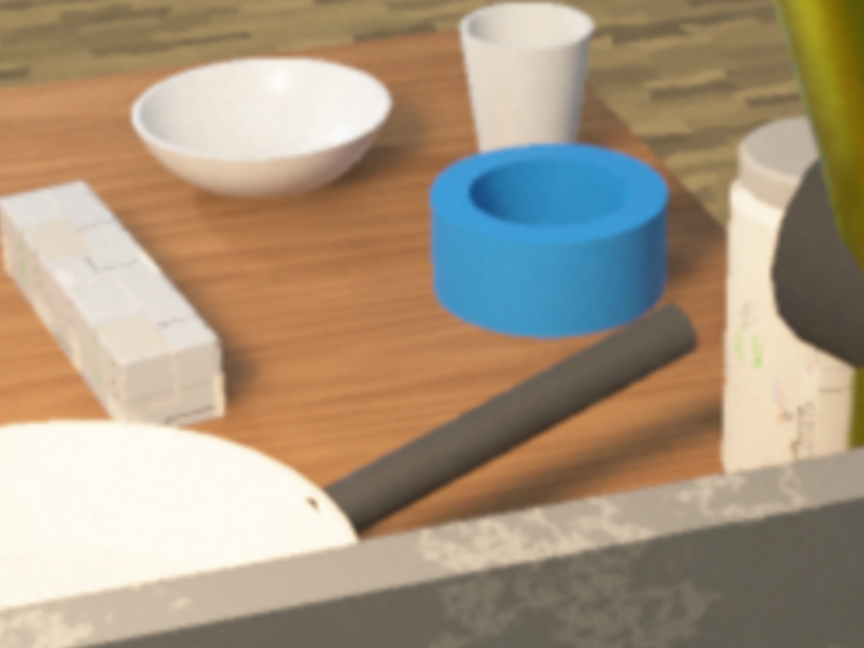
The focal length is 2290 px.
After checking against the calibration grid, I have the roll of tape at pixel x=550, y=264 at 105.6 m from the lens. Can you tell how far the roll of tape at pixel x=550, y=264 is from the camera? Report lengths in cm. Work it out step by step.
105.6 m can't be right, so I'll go by the picture.
True span ≈ 10.6 cm
Endpoints: (435, 239), (666, 239)
Span in the image = 666 − 435 = 231 px
Depth = focal length × true span / span in the image = 2290 × 10.6 / 231 = 105.1 cm
